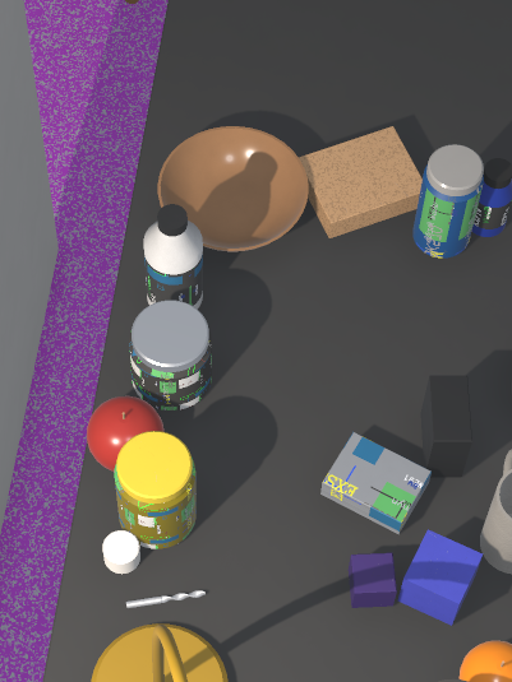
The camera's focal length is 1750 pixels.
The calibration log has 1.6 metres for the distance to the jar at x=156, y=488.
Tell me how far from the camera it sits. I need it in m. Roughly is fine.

In camera coordinates, the jar at x=156, y=488 has a depth of 1.6 metres.

